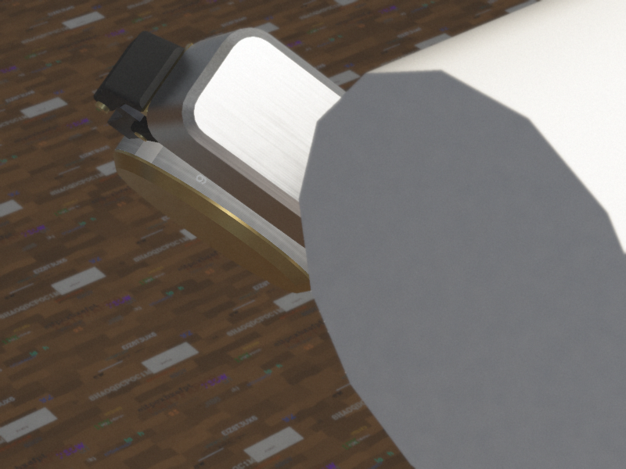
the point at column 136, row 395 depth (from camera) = 1978 millimetres
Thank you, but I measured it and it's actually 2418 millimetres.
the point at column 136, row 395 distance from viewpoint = 2418 millimetres
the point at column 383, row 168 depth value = 370 millimetres
